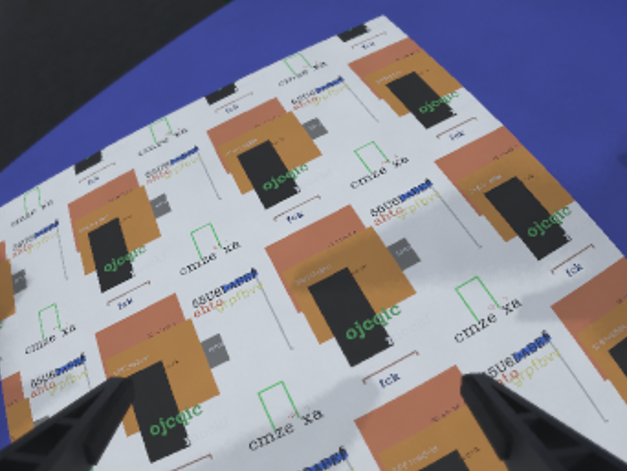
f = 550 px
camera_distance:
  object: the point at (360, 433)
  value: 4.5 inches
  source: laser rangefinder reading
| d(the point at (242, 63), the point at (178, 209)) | 2.6 inches |
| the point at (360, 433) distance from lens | 4.5 inches |
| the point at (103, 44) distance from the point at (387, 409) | 67.6 inches |
